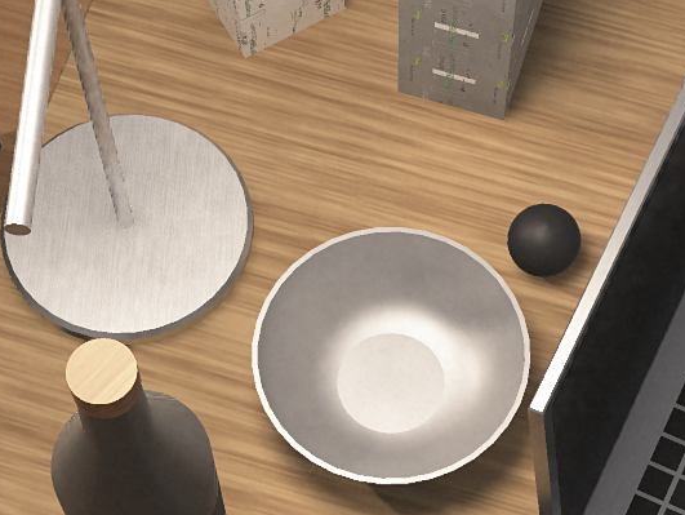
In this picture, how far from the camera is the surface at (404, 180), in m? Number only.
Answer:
1.277
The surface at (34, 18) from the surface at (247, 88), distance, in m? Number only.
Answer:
0.343
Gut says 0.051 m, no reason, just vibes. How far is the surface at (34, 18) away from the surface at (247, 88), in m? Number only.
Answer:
0.343
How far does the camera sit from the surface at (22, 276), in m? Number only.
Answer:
1.239
